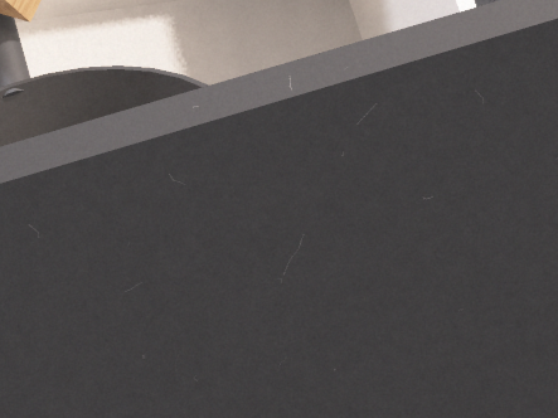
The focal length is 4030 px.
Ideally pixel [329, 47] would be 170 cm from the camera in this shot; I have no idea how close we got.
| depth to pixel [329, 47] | 241 cm. |
